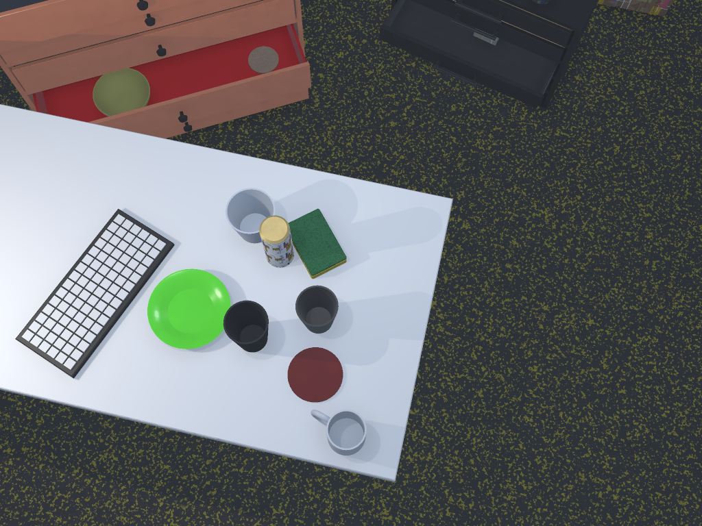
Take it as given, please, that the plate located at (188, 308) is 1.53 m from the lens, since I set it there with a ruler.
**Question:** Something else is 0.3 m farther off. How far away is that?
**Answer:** 1.83 m

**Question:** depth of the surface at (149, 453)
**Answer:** 2.34 m

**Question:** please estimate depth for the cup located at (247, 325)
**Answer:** 1.52 m

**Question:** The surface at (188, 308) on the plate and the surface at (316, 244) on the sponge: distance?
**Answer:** 0.26 m

